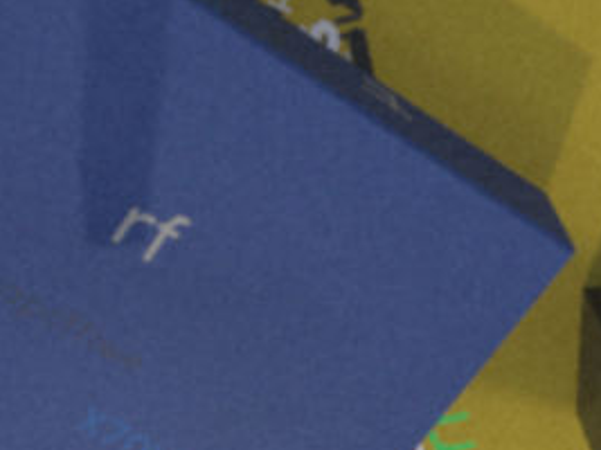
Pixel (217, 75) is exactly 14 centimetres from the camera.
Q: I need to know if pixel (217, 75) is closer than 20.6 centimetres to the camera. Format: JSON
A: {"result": true}
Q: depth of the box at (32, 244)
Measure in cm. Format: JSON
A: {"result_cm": 15}
